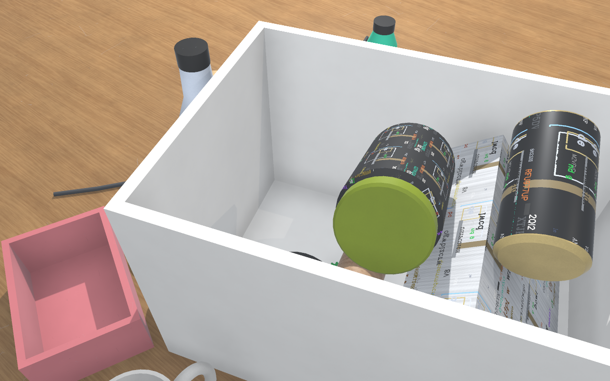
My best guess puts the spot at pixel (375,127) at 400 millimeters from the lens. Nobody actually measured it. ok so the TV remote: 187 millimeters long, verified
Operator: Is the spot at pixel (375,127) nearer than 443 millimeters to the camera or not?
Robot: no
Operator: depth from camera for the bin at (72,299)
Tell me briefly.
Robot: 544 millimeters from the camera.
